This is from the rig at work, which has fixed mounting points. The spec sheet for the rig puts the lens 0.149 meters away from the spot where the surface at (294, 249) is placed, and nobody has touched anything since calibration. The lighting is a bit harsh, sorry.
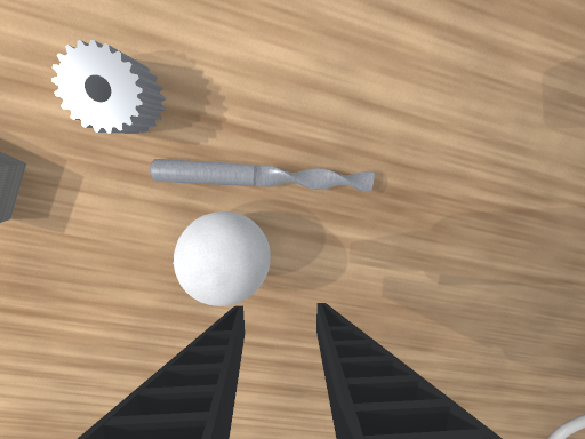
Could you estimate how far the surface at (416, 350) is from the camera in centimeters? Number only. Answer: 17.9
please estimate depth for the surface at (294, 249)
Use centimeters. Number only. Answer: 14.9
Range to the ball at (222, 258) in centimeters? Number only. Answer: 10.2
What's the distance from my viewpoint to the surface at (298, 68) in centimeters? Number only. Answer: 12.1
